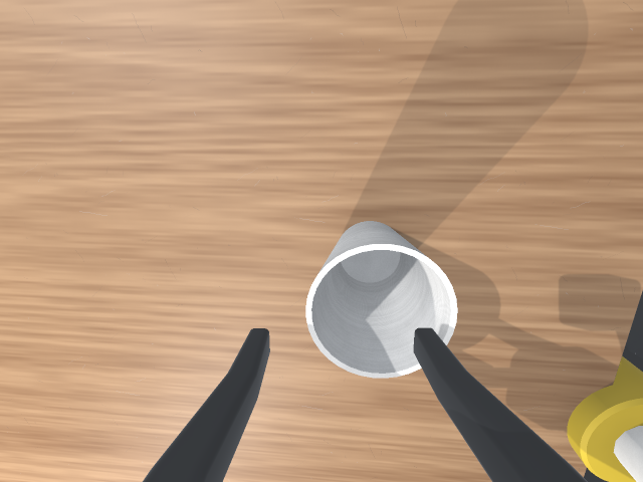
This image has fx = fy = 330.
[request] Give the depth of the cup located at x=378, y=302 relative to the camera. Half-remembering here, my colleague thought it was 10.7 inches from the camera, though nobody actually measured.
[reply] 9.1 inches.
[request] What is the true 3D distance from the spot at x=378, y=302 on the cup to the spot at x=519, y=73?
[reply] 7 inches.
